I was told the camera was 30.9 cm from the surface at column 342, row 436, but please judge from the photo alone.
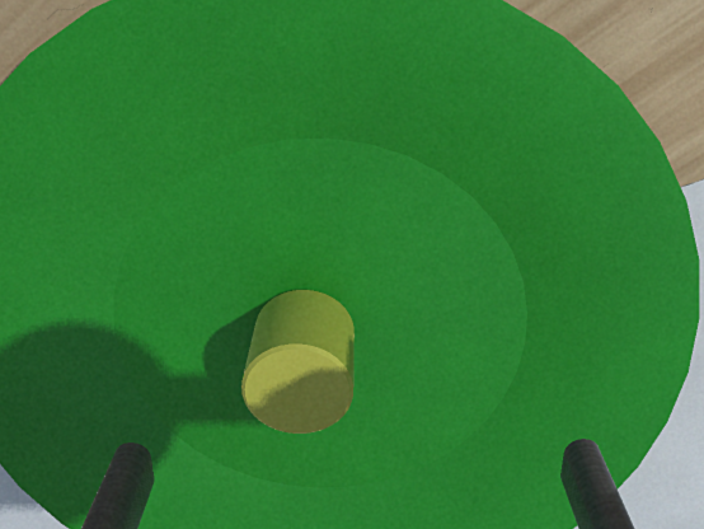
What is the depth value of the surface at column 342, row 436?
25.6 cm.
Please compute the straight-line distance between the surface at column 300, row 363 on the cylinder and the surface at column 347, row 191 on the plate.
5.1 cm.
